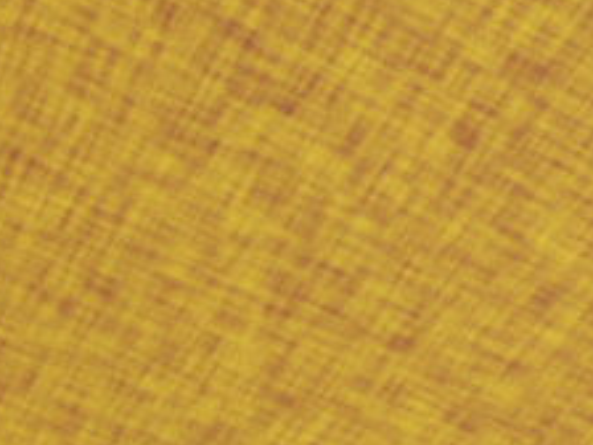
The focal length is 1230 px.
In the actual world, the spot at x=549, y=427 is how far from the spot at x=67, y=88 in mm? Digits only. 199
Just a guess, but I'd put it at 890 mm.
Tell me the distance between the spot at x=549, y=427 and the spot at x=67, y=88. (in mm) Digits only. 199
